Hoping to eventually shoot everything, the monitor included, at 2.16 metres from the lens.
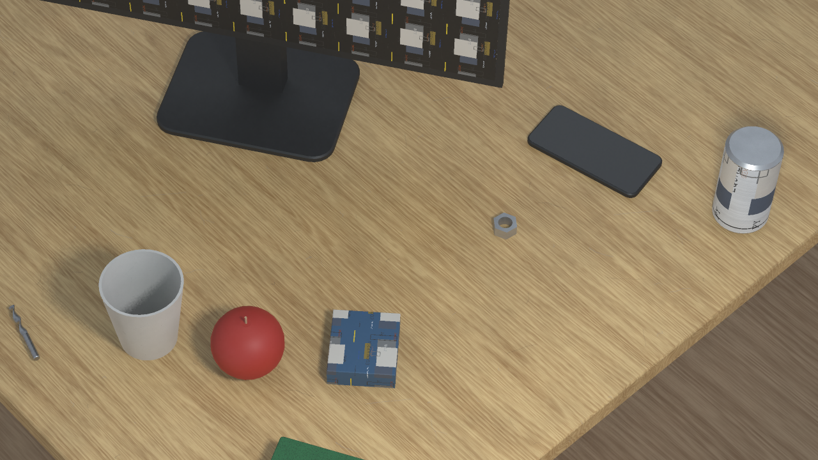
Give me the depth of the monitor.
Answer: 2.55 metres
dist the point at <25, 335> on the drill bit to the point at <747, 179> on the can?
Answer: 0.82 metres
